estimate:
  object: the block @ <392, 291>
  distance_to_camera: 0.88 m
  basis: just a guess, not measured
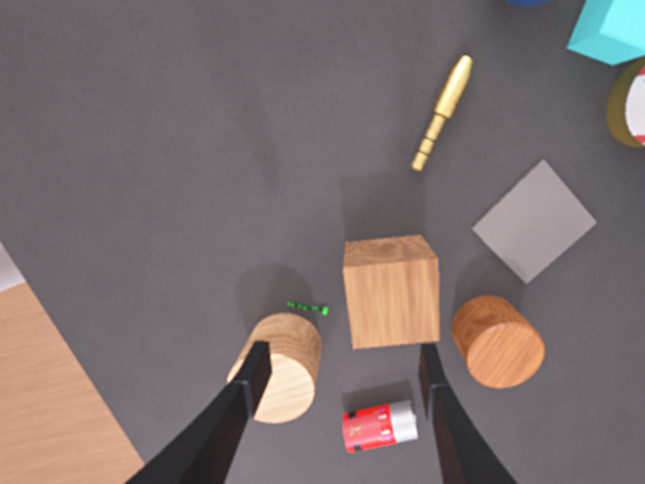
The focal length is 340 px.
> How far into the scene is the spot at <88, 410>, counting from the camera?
1.074 m
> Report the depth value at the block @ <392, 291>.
0.166 m
